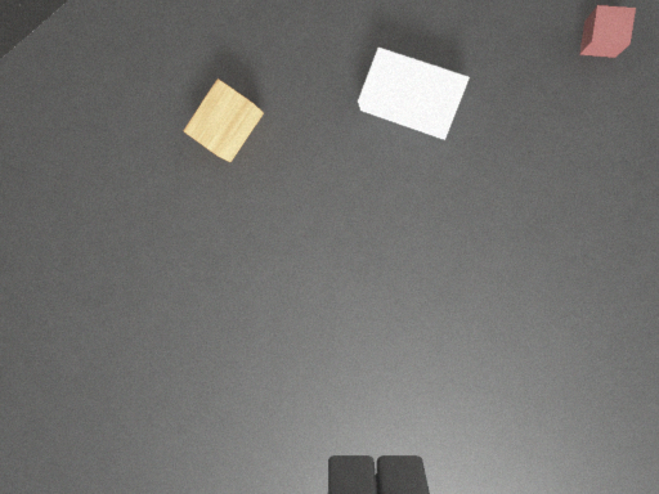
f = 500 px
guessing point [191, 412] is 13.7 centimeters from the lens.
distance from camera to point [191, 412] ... 39.8 centimeters.
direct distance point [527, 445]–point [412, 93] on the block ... 26.3 centimeters.
